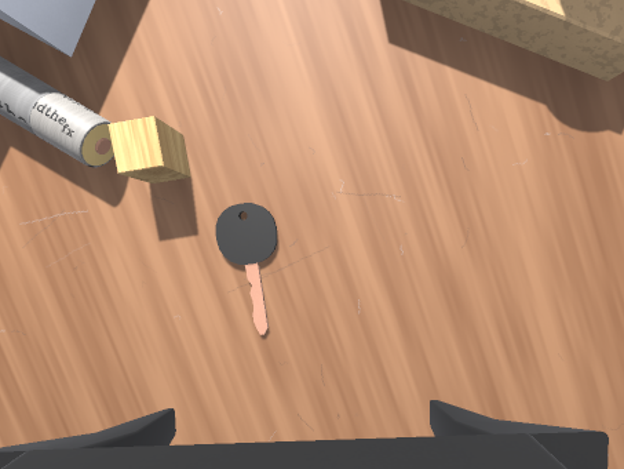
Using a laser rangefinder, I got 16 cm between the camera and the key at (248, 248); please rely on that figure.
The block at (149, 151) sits 14.2 cm from the camera.
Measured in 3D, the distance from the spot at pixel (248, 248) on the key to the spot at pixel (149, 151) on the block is 5.4 cm.
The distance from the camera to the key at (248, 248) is 16 cm.
